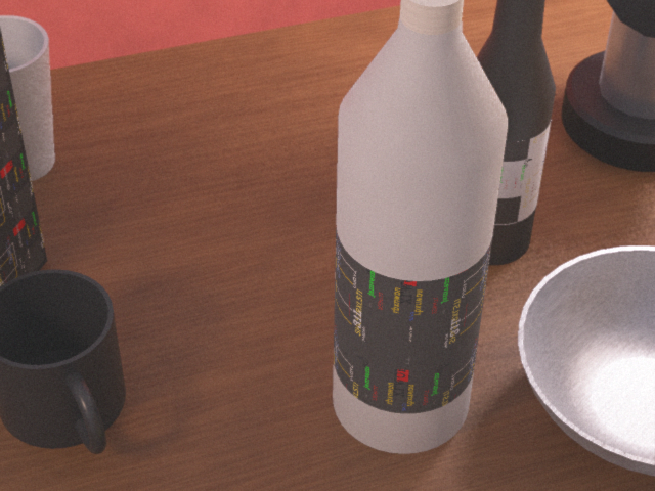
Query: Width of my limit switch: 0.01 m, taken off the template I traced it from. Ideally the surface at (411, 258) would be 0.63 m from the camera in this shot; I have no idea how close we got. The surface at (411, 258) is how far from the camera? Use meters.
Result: 0.687 m
